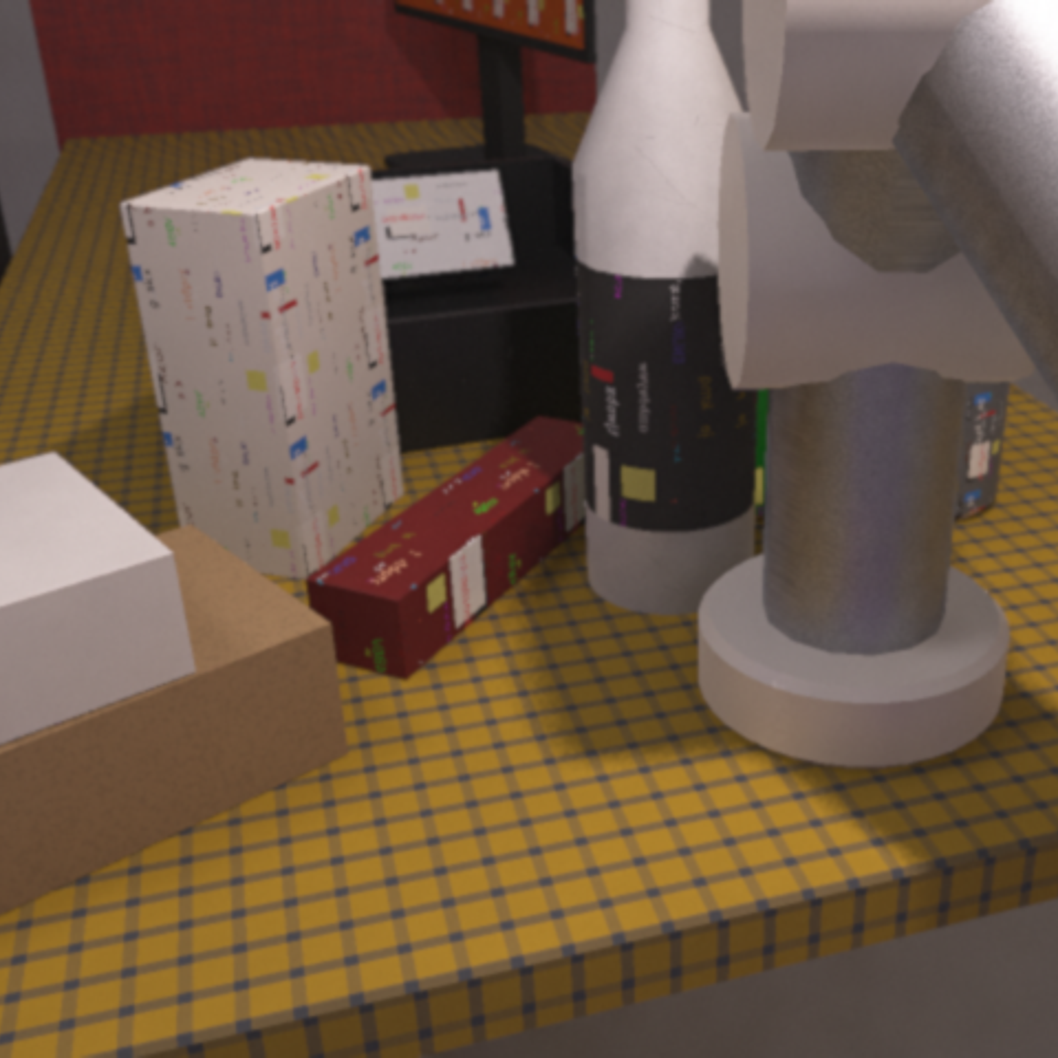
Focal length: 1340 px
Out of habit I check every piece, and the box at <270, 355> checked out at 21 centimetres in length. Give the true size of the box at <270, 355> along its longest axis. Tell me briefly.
According to the information above, 21 centimetres.
